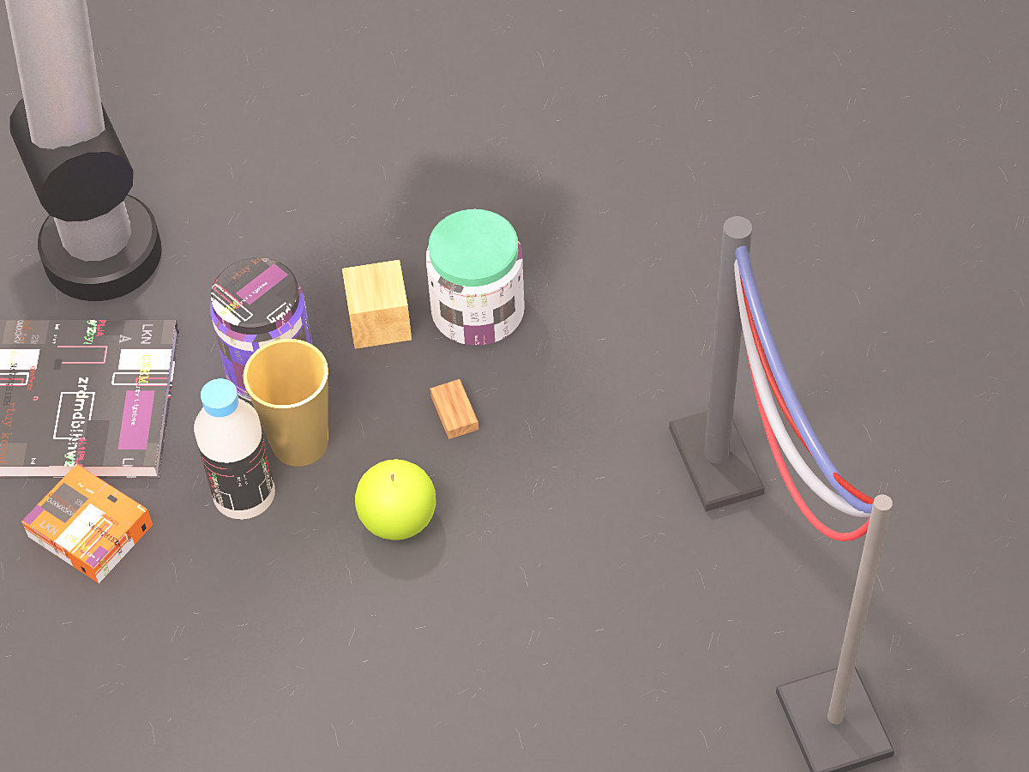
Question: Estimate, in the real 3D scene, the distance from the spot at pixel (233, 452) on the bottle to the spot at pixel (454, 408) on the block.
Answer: 0.23 m

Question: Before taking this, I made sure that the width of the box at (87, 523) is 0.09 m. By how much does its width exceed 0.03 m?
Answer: 0.06 m

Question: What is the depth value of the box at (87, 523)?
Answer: 1.86 m

